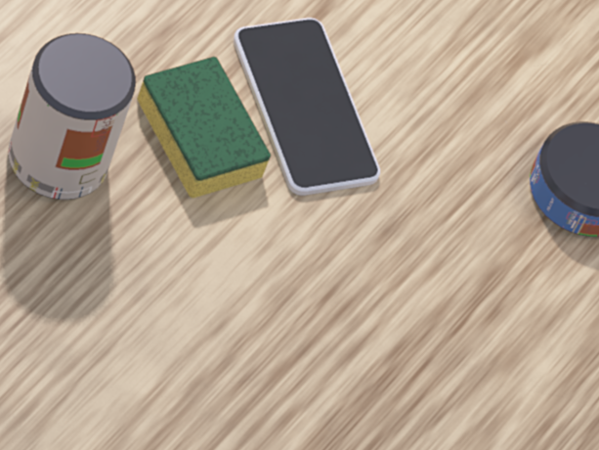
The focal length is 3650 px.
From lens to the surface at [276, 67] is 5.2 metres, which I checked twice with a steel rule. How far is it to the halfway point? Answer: 2.6 metres
